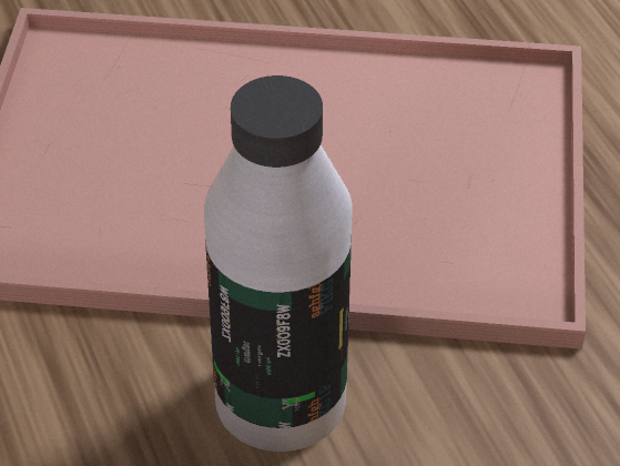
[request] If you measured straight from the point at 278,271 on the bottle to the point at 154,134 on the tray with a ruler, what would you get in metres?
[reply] Between the point at 278,271 on the bottle and the point at 154,134 on the tray, the distance is 0.206 m.
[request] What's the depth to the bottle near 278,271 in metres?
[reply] The bottle near 278,271 is at a depth of 0.557 m.
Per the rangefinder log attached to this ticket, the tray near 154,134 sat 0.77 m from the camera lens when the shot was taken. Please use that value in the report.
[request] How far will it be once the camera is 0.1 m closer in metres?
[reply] That comes to 0.67 m.
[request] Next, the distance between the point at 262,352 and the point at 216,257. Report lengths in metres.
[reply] Measured point to point, the point at 262,352 and the point at 216,257 are 0.044 m apart.
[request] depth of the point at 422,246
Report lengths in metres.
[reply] The distance from the camera to the point at 422,246 is 0.723 m.
